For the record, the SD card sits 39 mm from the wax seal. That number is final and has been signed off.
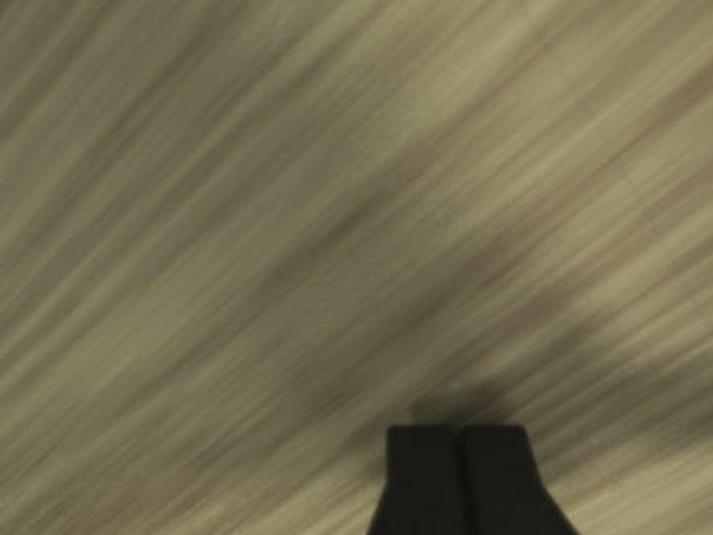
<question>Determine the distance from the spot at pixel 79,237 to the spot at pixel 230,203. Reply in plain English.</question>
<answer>A string stretched from the spot at pixel 79,237 to the spot at pixel 230,203 would measure 23 mm.</answer>
